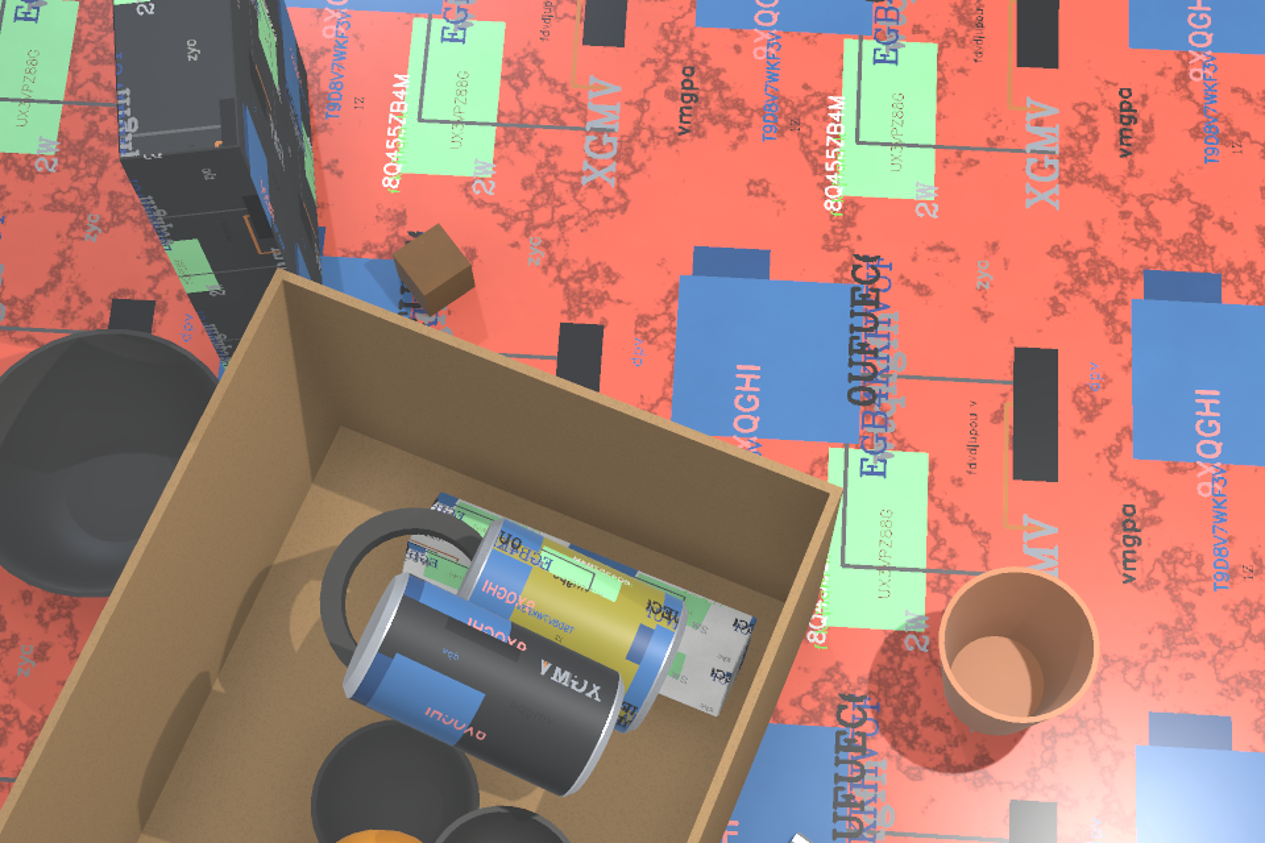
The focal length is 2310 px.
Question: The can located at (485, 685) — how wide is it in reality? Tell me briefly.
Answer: 6.5 cm wide.

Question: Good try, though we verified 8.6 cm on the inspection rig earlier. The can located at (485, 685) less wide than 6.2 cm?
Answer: no

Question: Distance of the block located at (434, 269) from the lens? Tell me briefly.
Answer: 178.2 cm.

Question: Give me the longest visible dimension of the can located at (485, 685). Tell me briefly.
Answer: 16.6 cm end to end.

